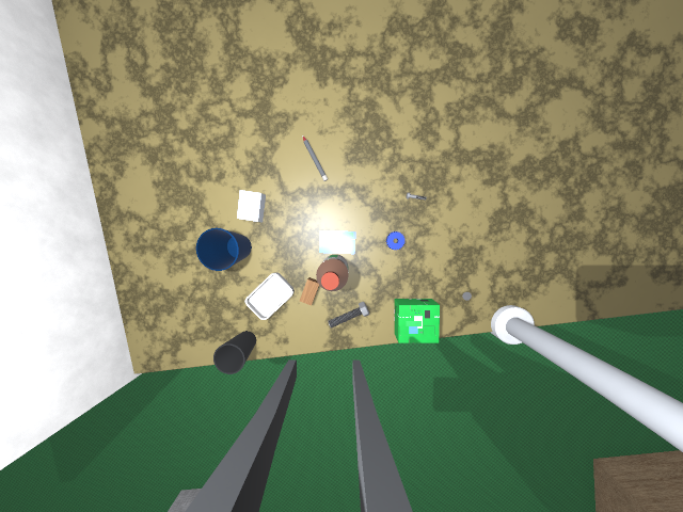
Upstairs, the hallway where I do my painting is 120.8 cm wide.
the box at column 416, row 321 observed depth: 54.4 cm
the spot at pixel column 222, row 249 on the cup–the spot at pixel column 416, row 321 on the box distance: 47.1 cm
